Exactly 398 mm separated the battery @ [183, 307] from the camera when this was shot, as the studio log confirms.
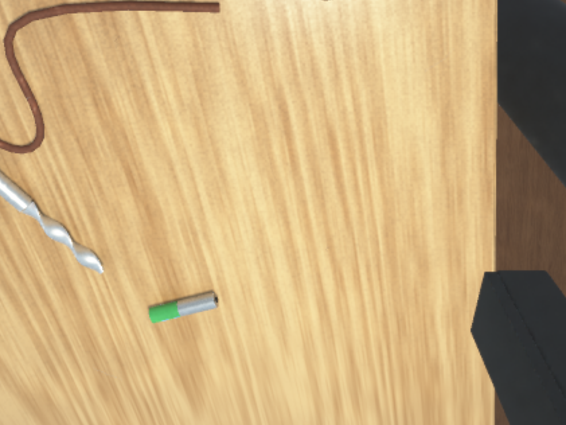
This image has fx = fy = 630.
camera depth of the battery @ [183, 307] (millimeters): 398
